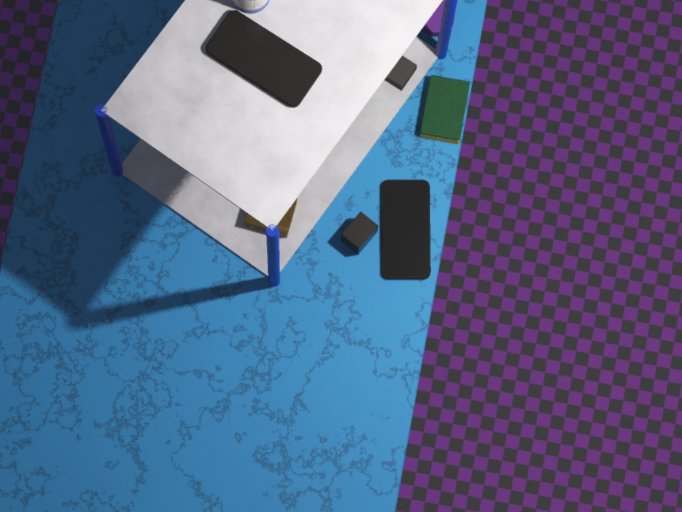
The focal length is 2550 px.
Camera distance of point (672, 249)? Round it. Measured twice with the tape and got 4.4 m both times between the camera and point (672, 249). 4.4 m
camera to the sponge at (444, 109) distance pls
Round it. 3.7 m
